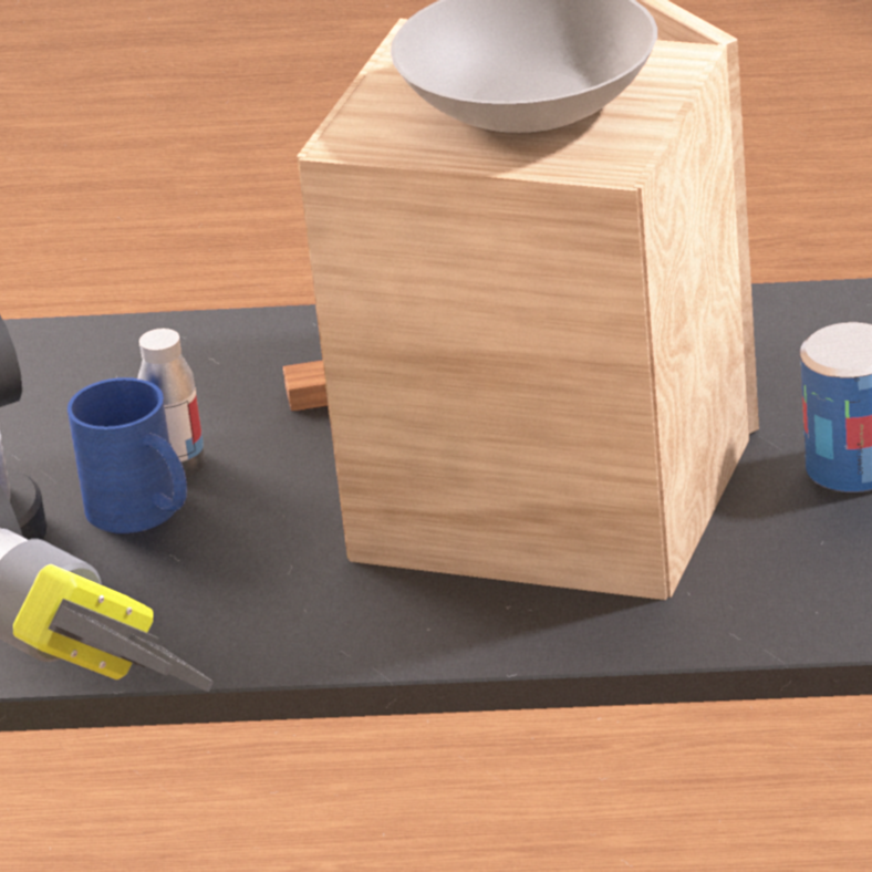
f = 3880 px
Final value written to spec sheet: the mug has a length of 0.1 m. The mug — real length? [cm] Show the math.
Real span = 10.0 cm, as given
Answer: 10.0 cm
